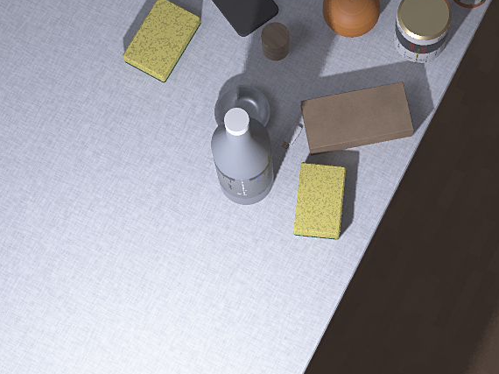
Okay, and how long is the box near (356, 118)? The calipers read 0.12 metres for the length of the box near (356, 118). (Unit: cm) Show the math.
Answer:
Actual span = 12.0 cm (from the question)
So the length is 12.0 cm.
